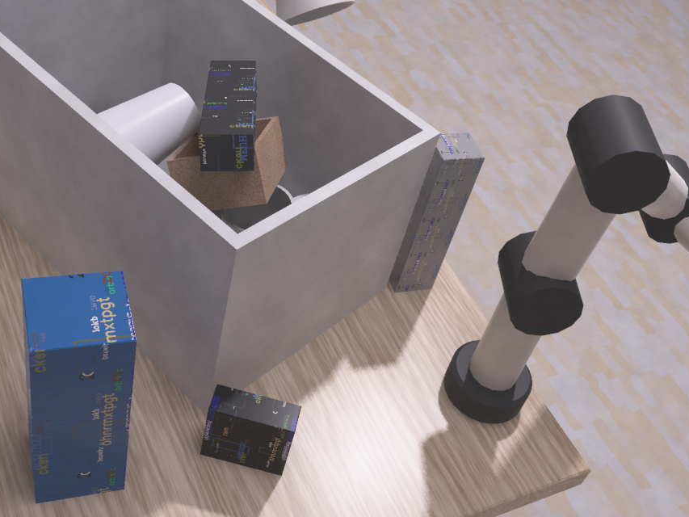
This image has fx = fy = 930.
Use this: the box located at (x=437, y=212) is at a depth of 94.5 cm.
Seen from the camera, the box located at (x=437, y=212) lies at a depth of 94.5 cm.
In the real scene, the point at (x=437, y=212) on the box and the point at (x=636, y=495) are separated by 122.1 cm, point to point.
